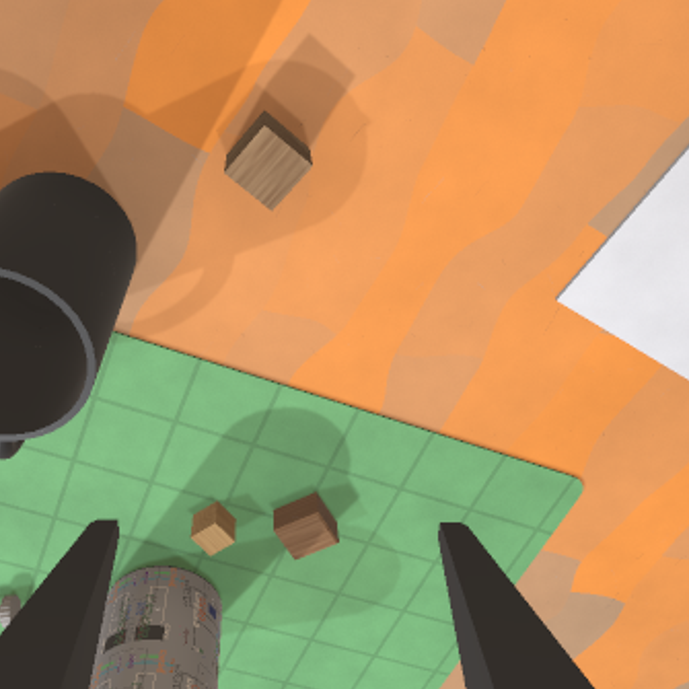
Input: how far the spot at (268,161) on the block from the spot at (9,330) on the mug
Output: About 14.6 centimeters.
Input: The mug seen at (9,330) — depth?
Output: About 34.8 centimeters.
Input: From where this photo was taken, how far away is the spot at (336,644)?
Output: About 52.7 centimeters.
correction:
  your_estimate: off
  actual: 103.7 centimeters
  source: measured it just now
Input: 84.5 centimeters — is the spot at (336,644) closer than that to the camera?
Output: No.
